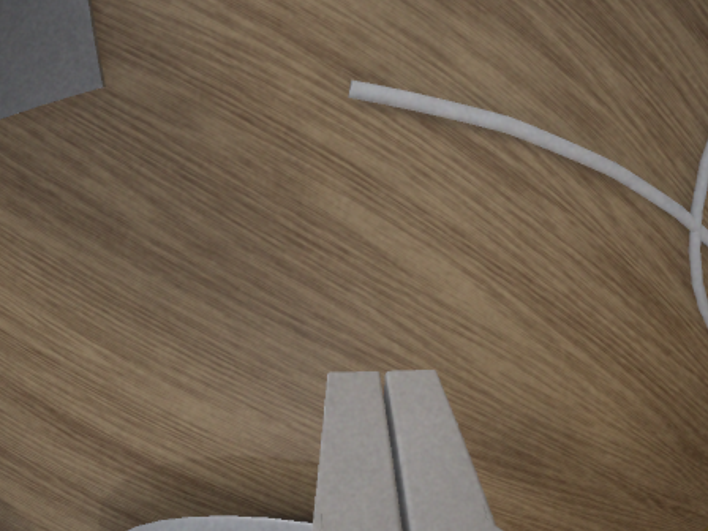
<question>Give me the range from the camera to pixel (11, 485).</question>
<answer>~182 millimeters.</answer>
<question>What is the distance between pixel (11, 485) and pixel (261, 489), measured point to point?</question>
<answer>~140 millimeters.</answer>
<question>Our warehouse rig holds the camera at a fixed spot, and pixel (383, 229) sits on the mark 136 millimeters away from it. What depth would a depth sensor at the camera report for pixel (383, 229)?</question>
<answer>136 millimeters.</answer>
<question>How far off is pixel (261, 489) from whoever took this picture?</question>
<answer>~180 millimeters.</answer>
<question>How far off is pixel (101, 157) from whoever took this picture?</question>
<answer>~121 millimeters.</answer>
